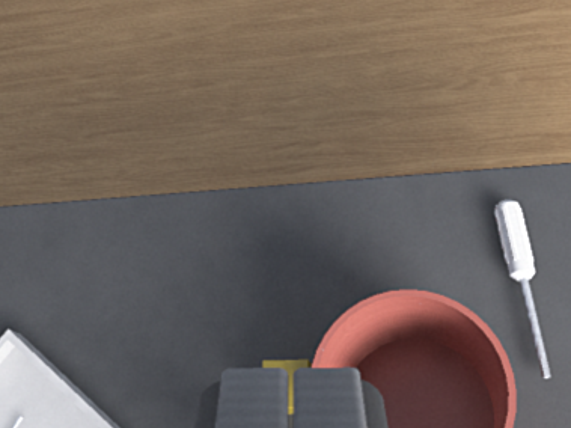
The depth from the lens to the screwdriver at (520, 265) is 15.1 inches.
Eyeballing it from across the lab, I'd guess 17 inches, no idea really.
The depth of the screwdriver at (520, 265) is 15.1 inches.
